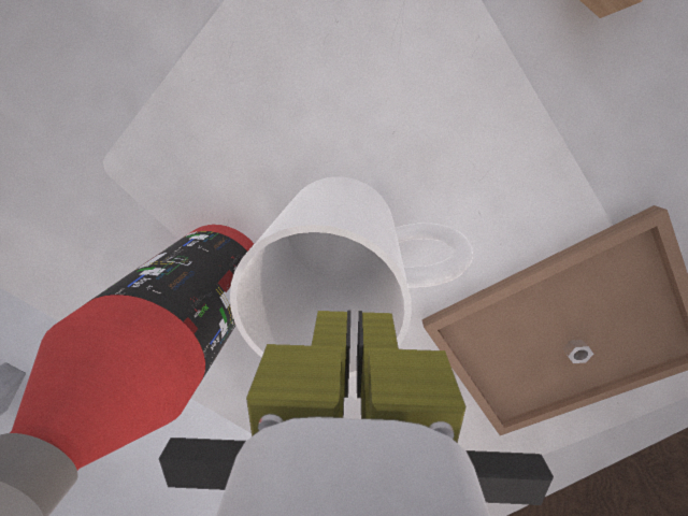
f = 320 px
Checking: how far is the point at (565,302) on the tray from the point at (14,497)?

30.6 centimeters.

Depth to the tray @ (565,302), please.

24.3 centimeters.

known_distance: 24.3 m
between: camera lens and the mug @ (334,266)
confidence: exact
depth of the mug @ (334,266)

24.3 m can't be right. It looks like about 24.3 centimeters.

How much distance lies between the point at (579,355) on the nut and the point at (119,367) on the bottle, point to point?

30.7 centimeters.

